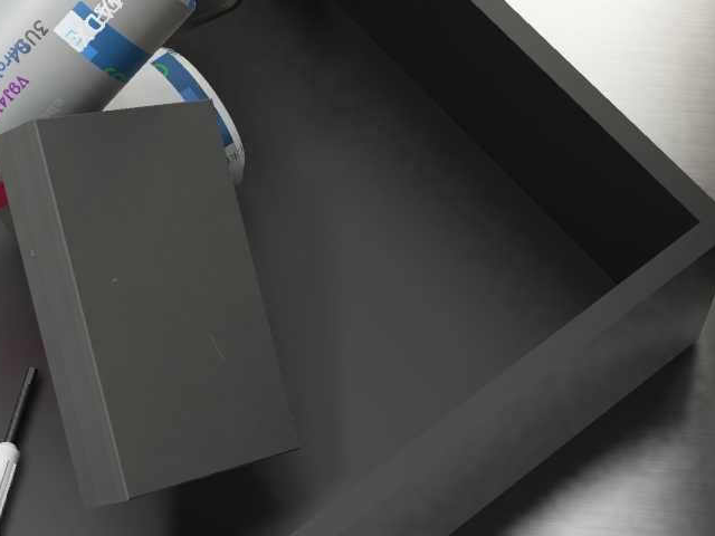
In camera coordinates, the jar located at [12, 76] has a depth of 85.8 cm.
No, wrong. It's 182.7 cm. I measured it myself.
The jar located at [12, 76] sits 182.7 cm from the camera.
